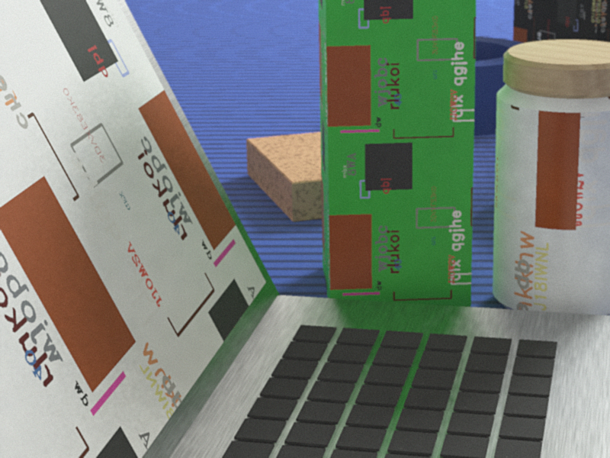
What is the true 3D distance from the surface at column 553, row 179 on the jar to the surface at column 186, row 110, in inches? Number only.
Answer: 19.2
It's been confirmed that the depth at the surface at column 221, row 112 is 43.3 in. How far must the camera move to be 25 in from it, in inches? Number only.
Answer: 18.3
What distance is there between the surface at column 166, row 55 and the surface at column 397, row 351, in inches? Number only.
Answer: 29.1
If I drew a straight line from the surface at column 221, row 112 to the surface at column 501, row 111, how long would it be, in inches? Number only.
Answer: 18
